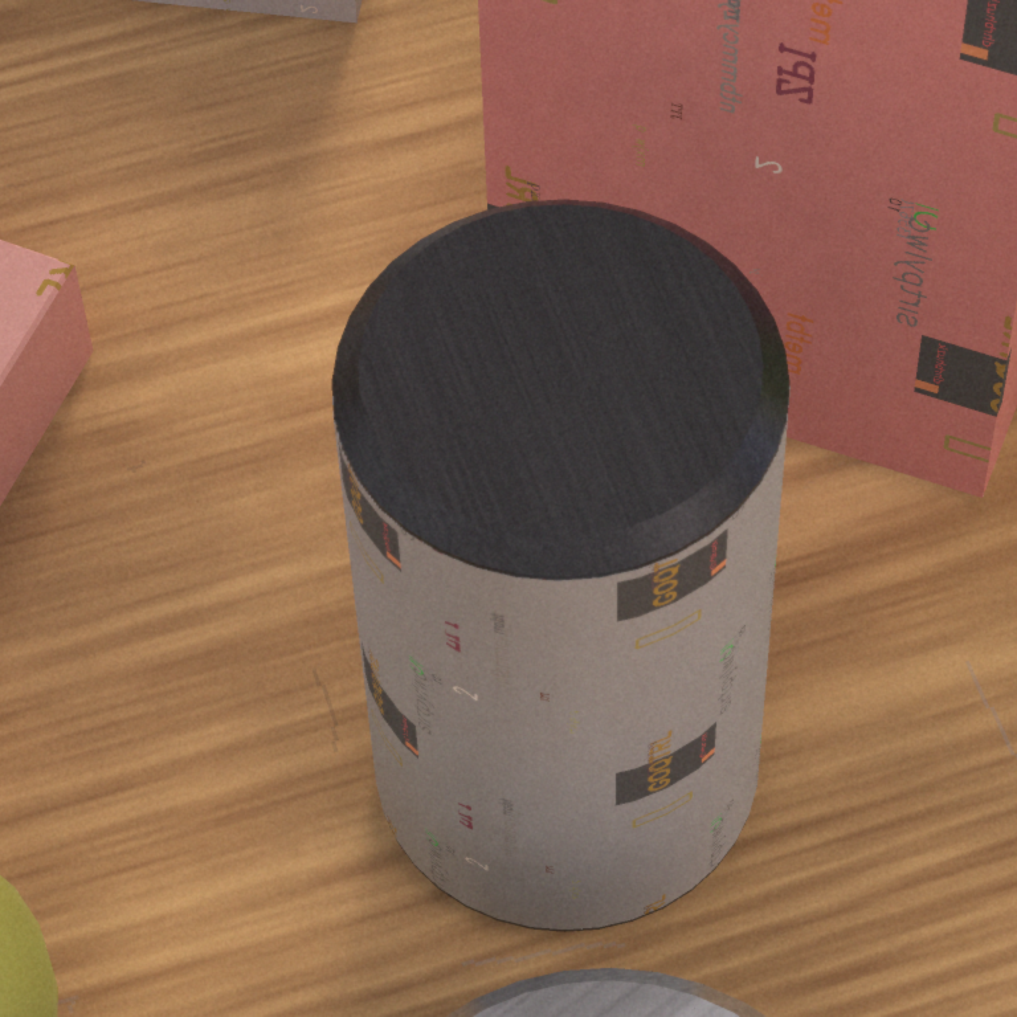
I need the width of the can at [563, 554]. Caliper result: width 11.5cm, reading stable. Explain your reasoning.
True size = 11.5 cm (from the question)
Answer: 11.5 cm
